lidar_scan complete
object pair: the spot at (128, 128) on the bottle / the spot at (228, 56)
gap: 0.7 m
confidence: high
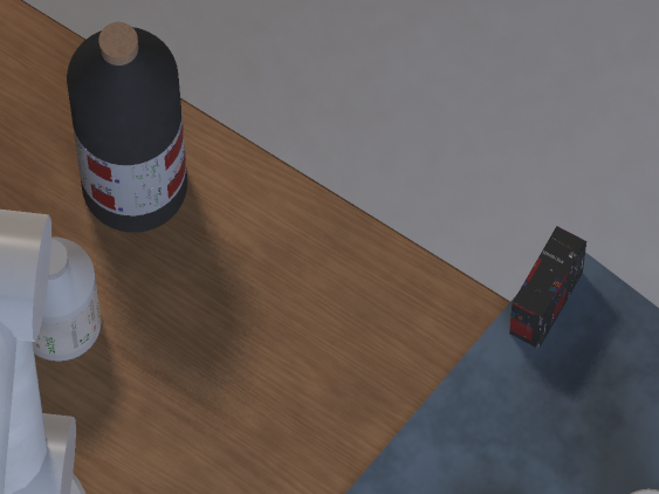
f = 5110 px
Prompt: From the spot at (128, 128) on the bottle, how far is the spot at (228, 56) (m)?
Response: 0.7 m

